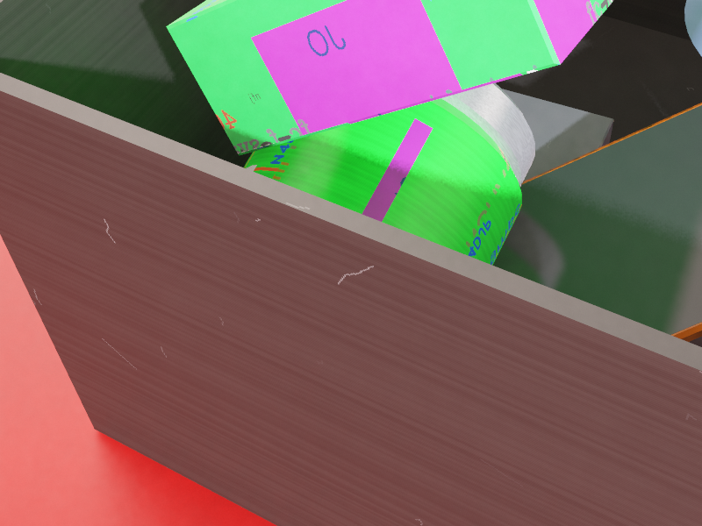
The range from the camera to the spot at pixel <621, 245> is 346 mm.
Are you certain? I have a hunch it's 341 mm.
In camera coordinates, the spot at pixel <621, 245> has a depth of 346 mm.
